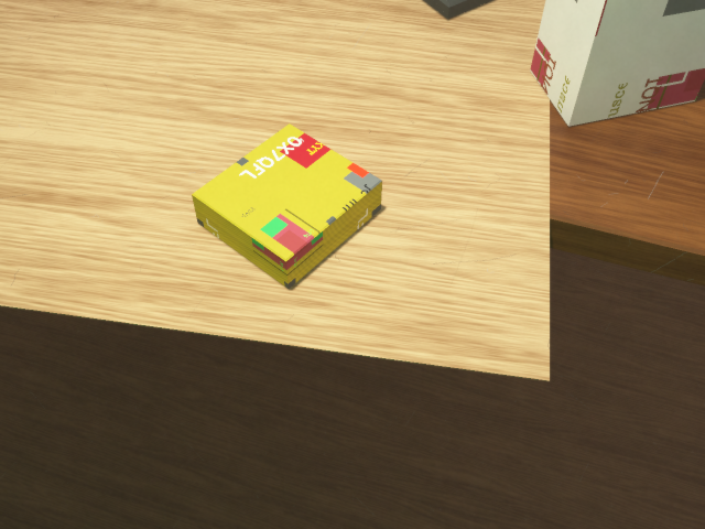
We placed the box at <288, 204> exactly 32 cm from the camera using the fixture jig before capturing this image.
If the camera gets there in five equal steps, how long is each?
6.4 cm
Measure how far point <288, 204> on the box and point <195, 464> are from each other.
Approx. 52.2 cm
